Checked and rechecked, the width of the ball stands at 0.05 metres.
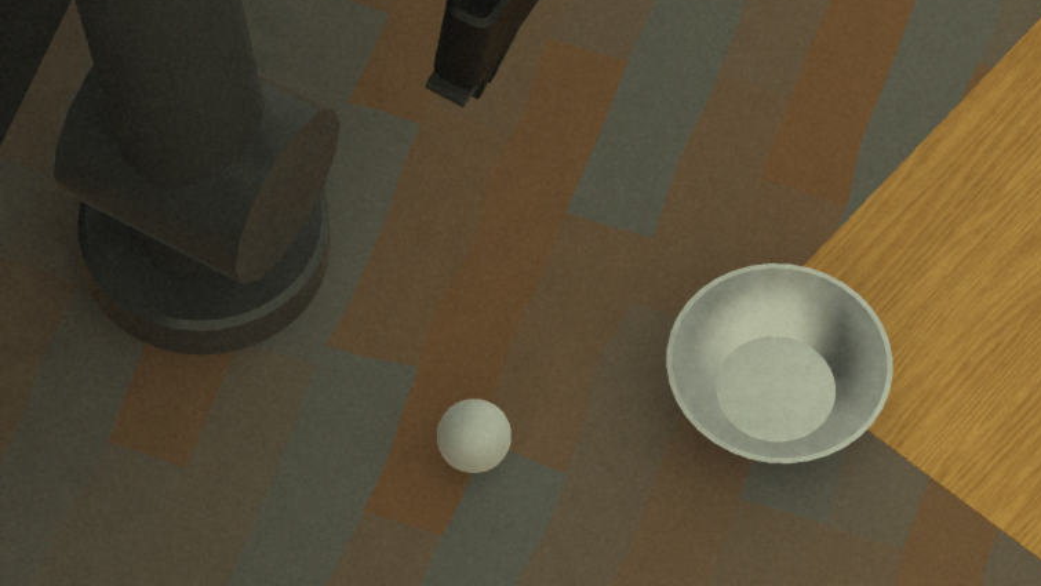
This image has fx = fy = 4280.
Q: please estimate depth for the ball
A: around 2.93 metres
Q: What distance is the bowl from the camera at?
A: around 3.03 metres
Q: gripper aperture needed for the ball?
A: 0.05 metres
